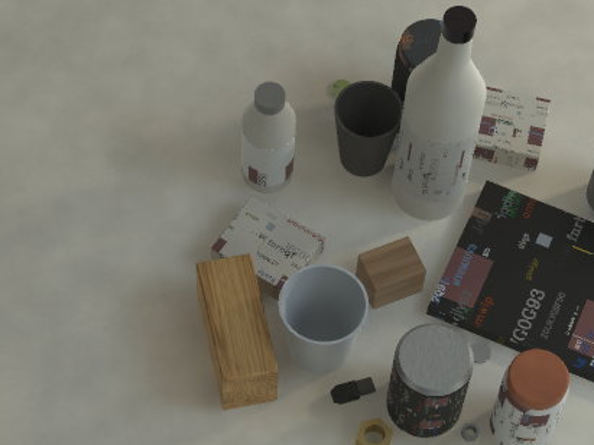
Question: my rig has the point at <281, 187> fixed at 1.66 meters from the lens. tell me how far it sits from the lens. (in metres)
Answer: 1.66

